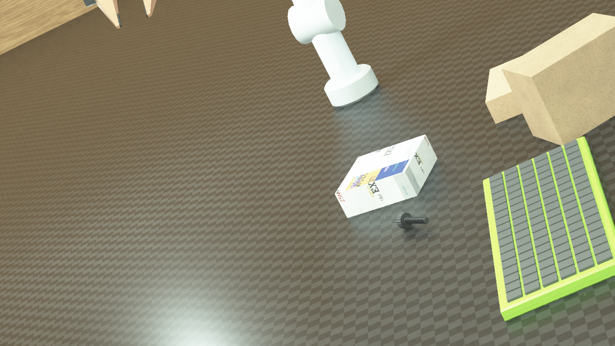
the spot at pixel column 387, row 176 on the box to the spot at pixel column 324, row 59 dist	1.7ft
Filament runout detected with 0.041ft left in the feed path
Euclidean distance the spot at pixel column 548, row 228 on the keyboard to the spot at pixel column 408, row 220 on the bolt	0.8ft
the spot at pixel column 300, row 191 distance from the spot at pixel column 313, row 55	2.2ft
